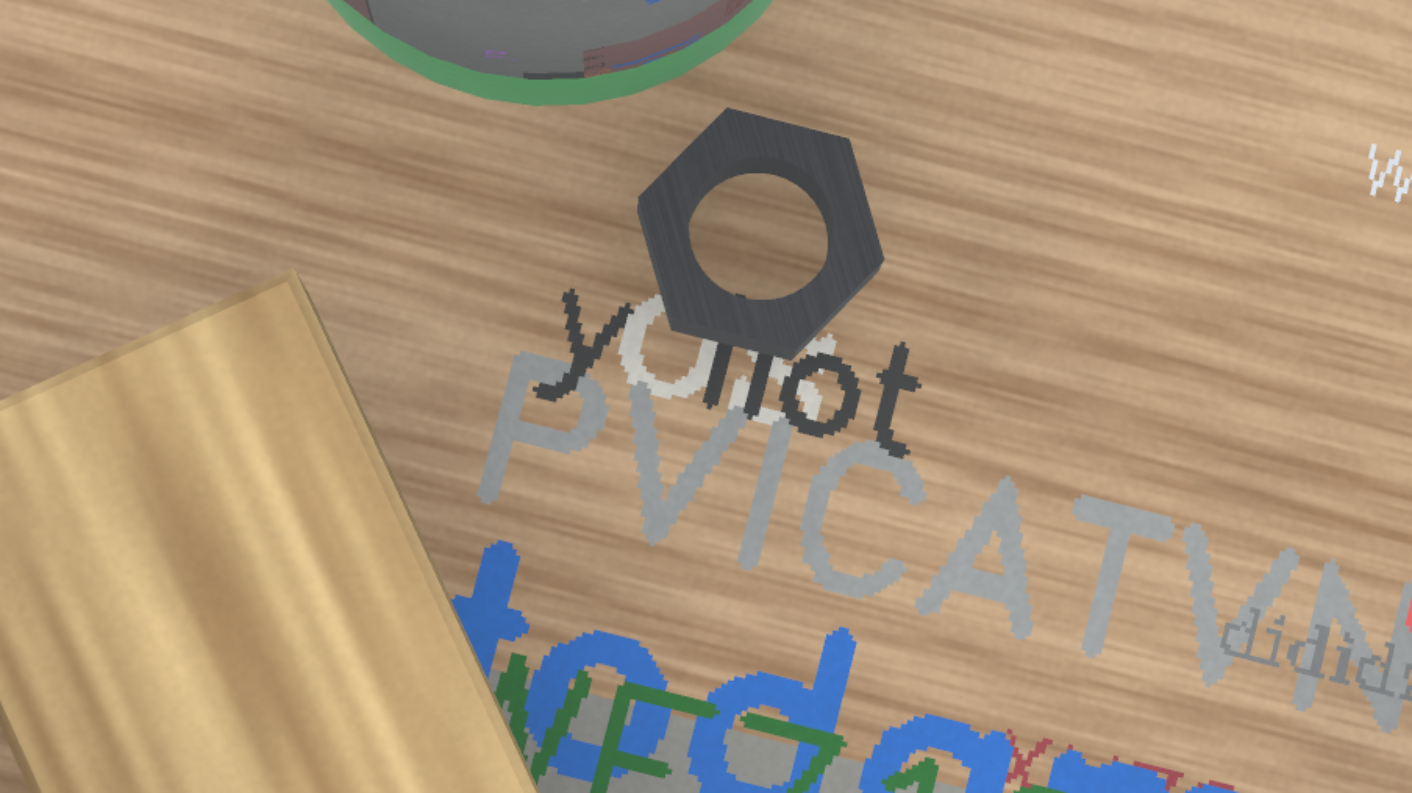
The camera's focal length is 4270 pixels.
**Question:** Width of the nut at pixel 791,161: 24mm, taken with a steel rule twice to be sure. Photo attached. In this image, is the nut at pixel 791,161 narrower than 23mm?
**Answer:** No.

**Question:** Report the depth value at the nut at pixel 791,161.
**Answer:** The range from the camera to the nut at pixel 791,161 is 400mm.

